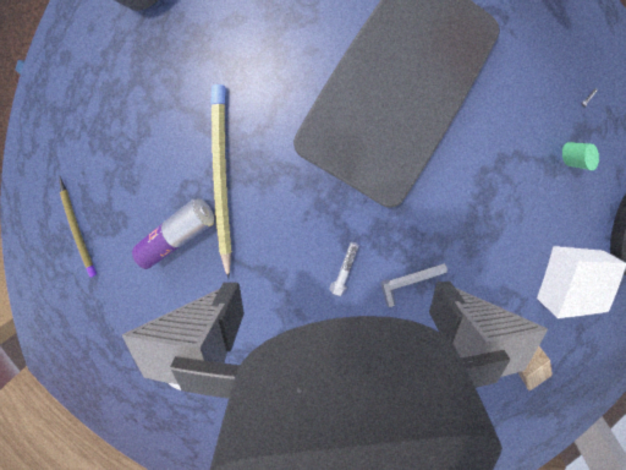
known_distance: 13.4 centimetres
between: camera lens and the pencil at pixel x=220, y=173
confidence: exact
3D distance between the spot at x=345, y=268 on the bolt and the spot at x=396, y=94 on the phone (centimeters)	9.1
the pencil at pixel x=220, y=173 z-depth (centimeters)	13.4
